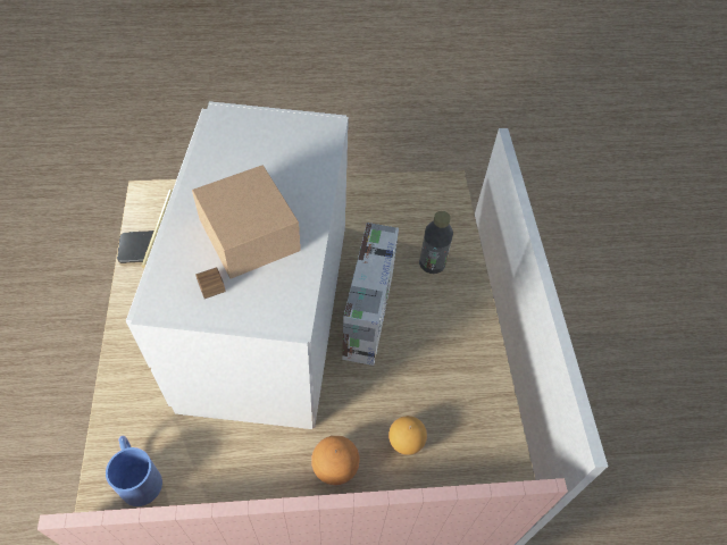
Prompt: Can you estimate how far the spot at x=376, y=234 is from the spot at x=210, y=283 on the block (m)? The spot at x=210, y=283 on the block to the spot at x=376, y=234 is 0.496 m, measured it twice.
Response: 0.496

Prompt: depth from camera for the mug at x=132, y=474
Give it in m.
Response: 1.407

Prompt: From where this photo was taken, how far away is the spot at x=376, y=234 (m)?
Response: 1.553

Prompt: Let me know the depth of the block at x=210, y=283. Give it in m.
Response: 1.179

